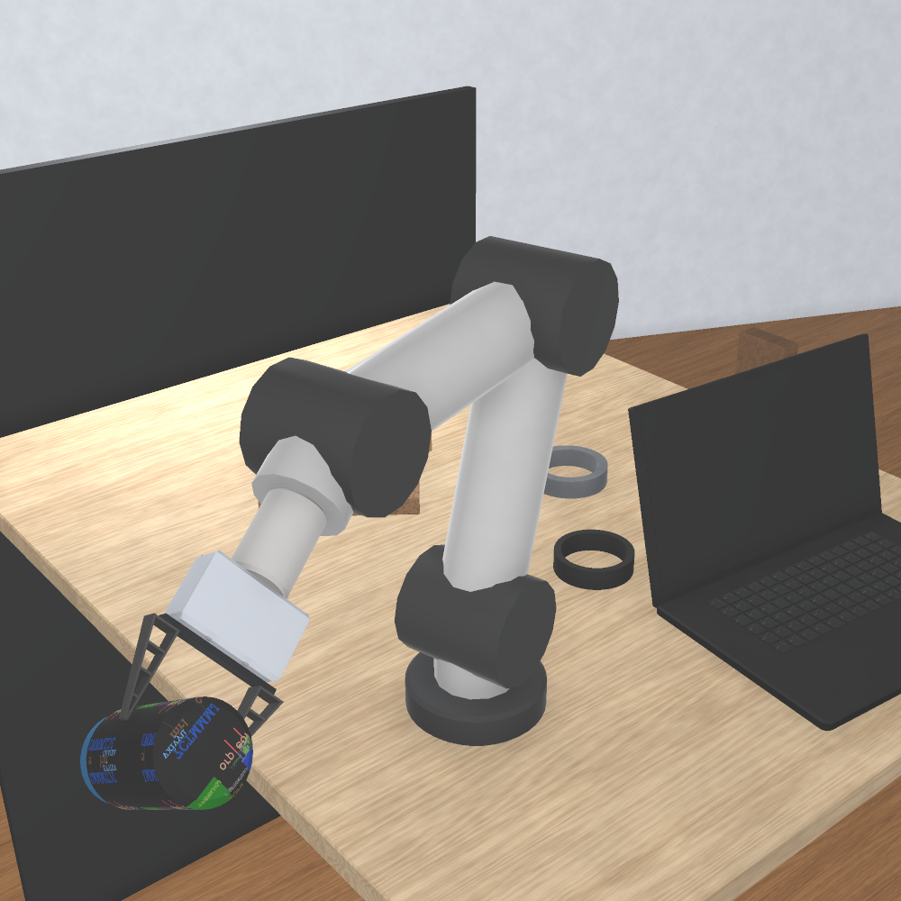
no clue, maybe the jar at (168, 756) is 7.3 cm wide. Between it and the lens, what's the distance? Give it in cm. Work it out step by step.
Physical span ≈ 6.9 cm
Endpoints: (166, 702), (166, 809)
Span in the image = 809 − 702 = 107 px
Focal length ≈ 1290 px
Distance from the camera = focal length × physical span / span in the image = 1290 × 6.9 / 107 = 83.2 cm
